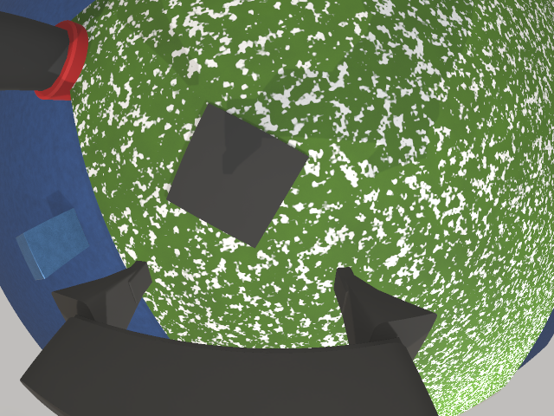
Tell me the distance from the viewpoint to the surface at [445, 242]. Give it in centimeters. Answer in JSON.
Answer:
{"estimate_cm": 19.4}
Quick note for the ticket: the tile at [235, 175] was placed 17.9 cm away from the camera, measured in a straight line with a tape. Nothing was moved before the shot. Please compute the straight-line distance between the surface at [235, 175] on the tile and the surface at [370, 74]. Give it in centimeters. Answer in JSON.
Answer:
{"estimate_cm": 13.4}
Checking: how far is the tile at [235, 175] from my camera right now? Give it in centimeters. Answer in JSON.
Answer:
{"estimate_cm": 17.9}
